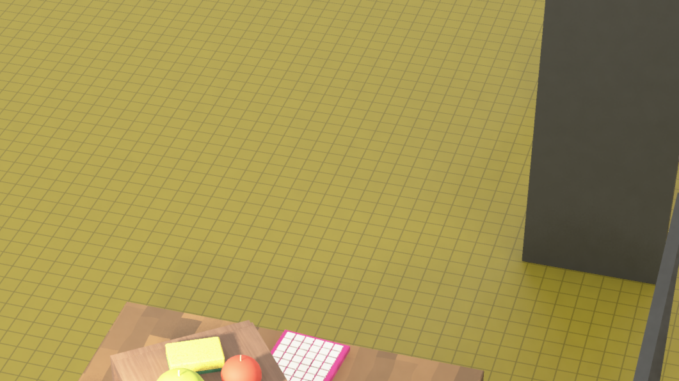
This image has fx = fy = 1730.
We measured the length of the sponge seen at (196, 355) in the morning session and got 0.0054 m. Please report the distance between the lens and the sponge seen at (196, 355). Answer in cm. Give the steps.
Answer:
0.0054 m can't be right, so I'll go by the picture.
Actual size ~ 8.7 cm
Edges: (167, 361), (222, 353)
Size in pixels = sqrt((222 - 167)**2 + (361 - 353)**2) = 56 px
Distance from the camera = focal length * actual size / size in pixels = 1730 * 8.7 / 56 = 268.8 cm
